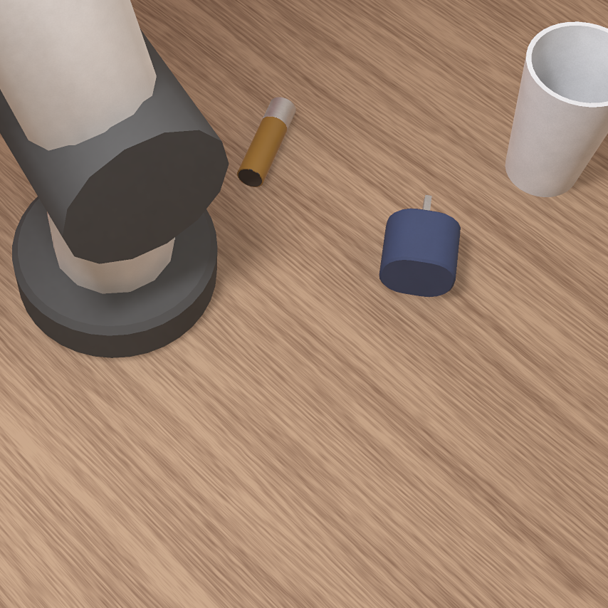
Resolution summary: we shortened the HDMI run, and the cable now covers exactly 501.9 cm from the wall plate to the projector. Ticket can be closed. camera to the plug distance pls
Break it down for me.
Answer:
Actual span ≈ 4.4 cm
Endpoints: (383, 240), (457, 250)
Span in pixels = √((457 - 383)² + (250 - 240)²) = 75 px
Focal length ≈ 1170 px
Depth = focal length · actual span / span in pixels = 1170 · 4.4 / 75 = 68.6 cm
